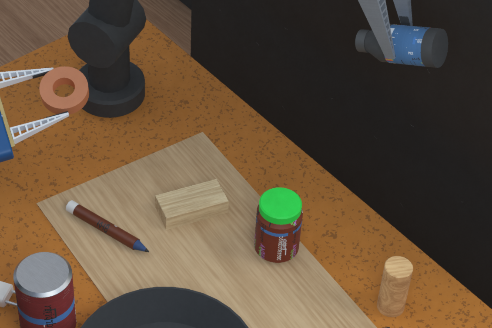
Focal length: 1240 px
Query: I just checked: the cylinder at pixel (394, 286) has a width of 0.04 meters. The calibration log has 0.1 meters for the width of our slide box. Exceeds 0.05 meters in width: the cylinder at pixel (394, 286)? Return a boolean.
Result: false
